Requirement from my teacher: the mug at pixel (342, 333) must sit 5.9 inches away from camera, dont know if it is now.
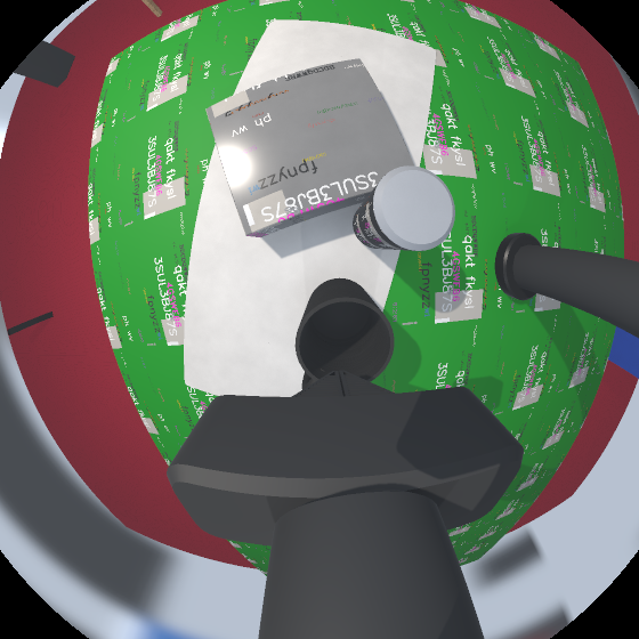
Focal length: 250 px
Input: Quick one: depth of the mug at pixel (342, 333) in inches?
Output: approximately 11.2 inches
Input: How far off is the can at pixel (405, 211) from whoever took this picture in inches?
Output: approximately 4.9 inches
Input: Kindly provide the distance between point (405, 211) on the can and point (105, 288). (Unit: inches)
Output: approximately 16.6 inches
